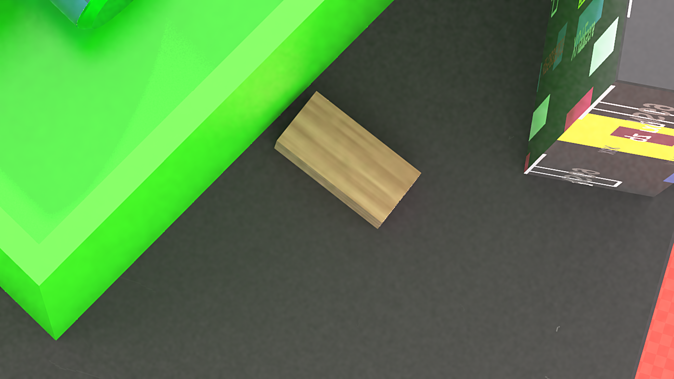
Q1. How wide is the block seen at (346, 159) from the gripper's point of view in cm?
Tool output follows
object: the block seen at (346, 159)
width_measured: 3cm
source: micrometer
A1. 3cm

